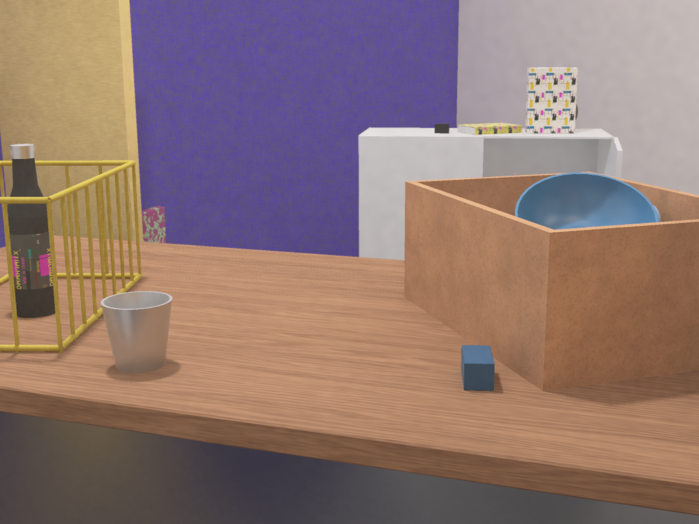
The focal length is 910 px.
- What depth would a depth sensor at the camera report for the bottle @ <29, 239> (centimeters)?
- Around 121.5 centimetres.
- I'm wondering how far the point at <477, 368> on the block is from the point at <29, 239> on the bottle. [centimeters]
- Around 63.2 centimetres.
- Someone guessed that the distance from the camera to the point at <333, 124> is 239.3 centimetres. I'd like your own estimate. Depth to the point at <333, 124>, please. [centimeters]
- Around 519.7 centimetres.
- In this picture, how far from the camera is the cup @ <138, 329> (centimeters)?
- Around 100.3 centimetres.
